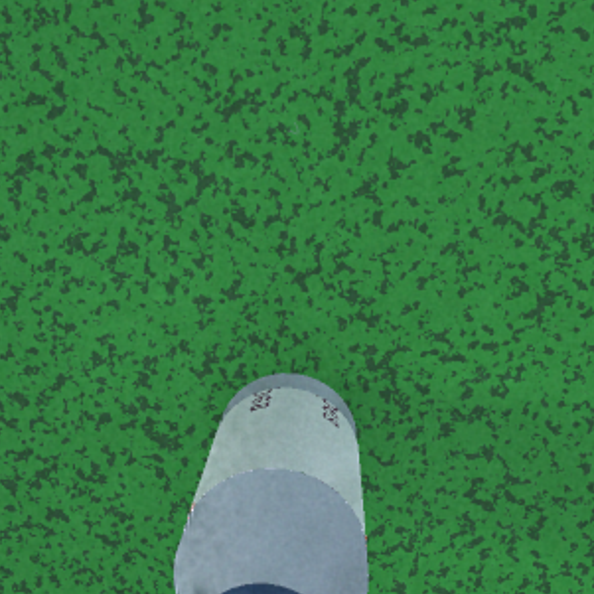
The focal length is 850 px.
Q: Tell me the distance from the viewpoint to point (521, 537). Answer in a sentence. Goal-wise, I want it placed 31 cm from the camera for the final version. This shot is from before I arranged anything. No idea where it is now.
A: I'd say 29 cm.
